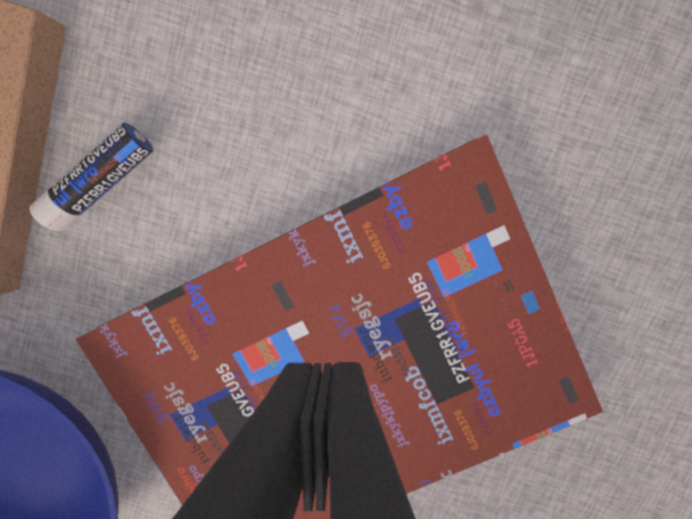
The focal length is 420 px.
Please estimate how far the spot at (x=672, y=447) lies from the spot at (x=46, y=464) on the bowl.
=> 0.37 metres
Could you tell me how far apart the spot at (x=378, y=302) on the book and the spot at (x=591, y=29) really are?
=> 0.169 metres
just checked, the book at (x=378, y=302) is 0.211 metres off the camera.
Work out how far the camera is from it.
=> 0.211 metres
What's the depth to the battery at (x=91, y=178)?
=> 0.206 metres
